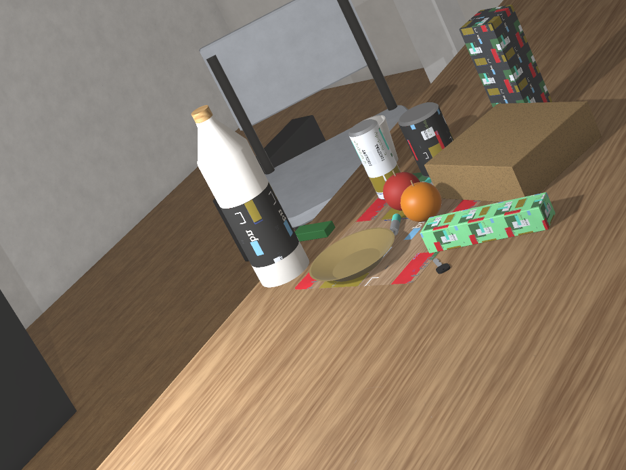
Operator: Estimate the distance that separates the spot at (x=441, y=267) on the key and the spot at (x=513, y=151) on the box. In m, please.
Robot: The distance from the spot at (x=441, y=267) on the key to the spot at (x=513, y=151) on the box is 0.23 metres.
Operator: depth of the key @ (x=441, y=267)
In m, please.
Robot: The z-distance from the camera to the key @ (x=441, y=267) is 1.98 metres.
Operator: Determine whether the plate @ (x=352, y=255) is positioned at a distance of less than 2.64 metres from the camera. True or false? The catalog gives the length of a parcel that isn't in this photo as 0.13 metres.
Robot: true
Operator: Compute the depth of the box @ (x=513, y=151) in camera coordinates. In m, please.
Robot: The depth of the box @ (x=513, y=151) is 2.06 metres.
